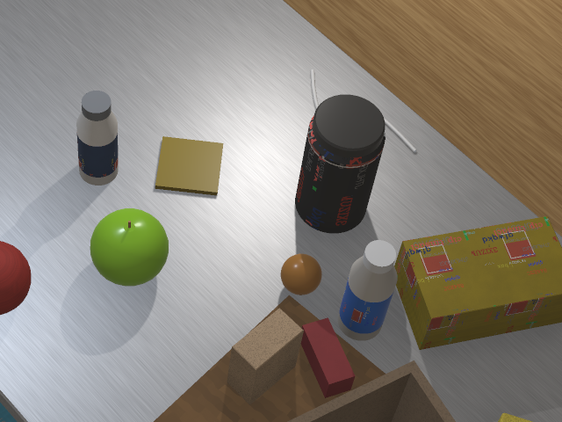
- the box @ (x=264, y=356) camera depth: 1168mm
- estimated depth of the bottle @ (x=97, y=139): 1287mm
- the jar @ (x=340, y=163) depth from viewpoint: 1239mm
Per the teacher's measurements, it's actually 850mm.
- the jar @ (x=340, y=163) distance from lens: 850mm
